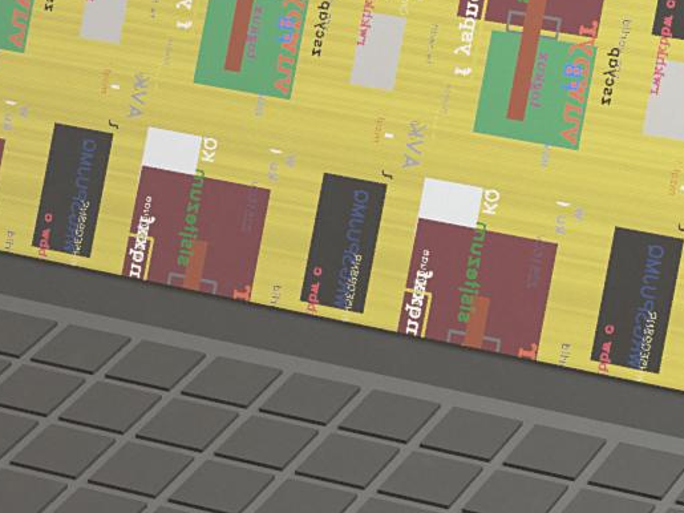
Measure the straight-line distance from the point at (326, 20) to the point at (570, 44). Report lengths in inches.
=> 2.3 inches
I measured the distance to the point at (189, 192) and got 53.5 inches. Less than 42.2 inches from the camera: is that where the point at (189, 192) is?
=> No
